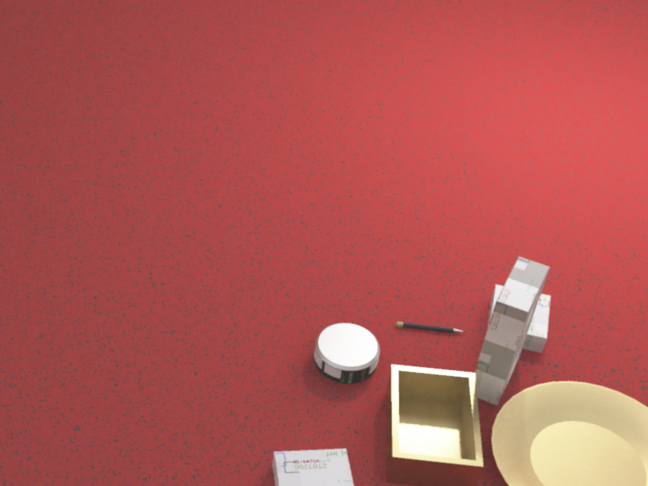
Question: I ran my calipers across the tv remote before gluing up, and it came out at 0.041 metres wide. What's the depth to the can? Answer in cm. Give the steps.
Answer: Real span ≈ 8.2 cm
Edges: (314, 348), (378, 359)
Span in pixels = sqrt((378 - 314)^2 + (359 - 348)^2) = 65 px
Focal length ≈ 1010 px
Depth = focal length * real span / span in pixels = 1010 * 8.2 / 65 = 127.4 cm
